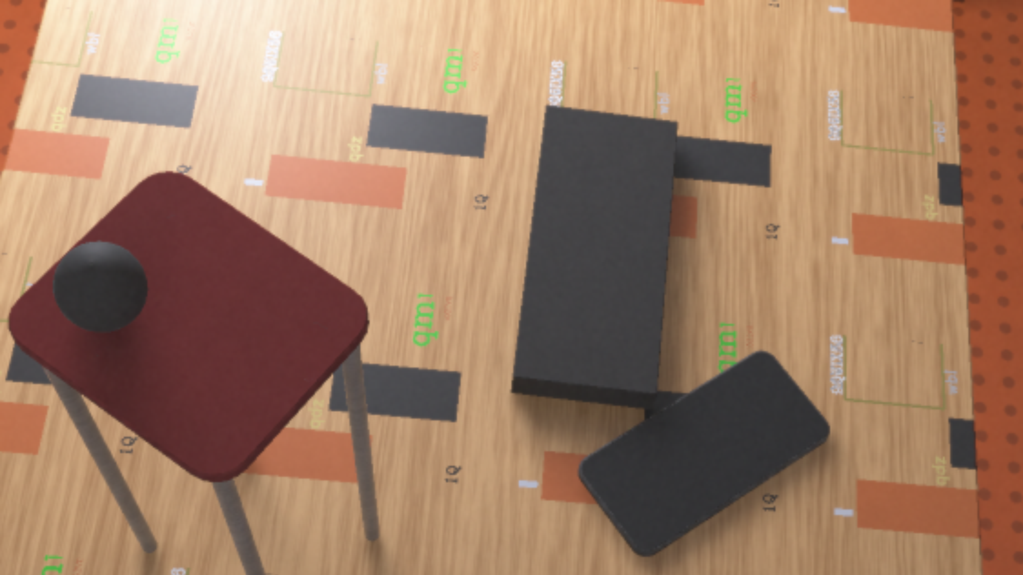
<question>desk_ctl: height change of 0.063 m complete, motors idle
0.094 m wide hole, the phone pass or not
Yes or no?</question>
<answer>yes</answer>
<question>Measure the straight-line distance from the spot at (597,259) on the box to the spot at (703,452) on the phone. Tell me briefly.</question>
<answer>roughly 0.147 m</answer>
